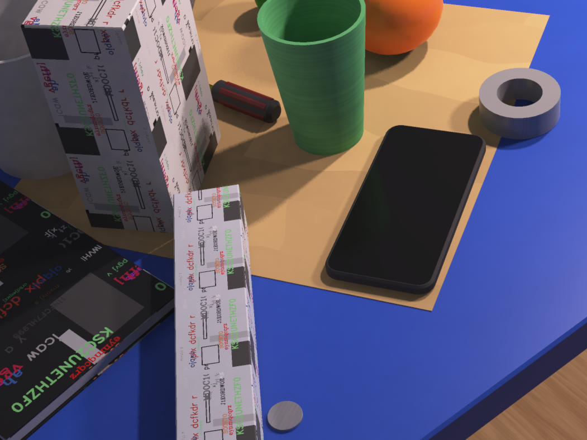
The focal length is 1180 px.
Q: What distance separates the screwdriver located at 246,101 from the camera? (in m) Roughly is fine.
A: 0.86m
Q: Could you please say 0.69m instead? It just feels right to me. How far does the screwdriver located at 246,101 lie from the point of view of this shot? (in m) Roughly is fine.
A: 0.86m
